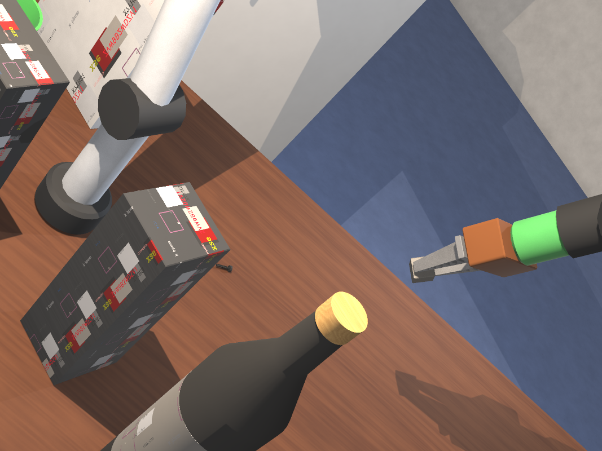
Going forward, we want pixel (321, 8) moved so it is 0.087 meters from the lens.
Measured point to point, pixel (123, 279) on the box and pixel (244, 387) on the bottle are 0.139 meters apart.
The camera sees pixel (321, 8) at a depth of 1.855 meters.
